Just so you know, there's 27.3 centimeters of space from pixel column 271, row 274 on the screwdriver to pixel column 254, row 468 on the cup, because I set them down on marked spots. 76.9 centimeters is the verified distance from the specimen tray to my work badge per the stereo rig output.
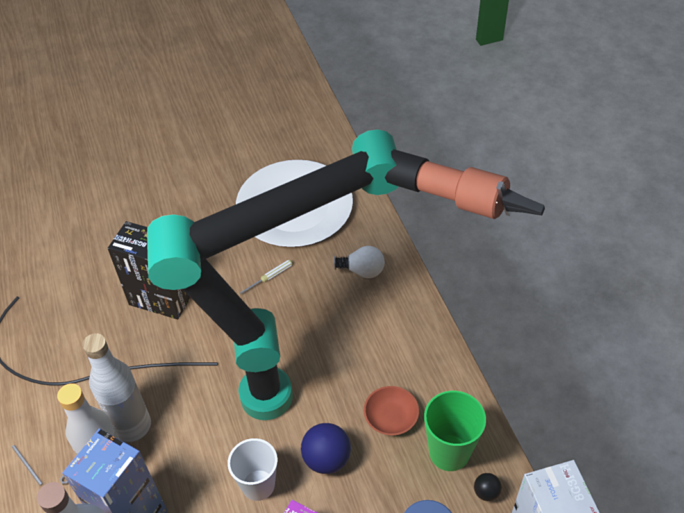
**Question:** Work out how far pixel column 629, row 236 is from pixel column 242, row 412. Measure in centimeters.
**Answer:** About 132.1 centimeters.

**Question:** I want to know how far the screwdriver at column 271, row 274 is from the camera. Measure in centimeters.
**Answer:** About 113.2 centimeters.

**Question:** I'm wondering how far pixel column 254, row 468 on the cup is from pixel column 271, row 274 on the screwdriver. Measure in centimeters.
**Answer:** 27.3 centimeters.

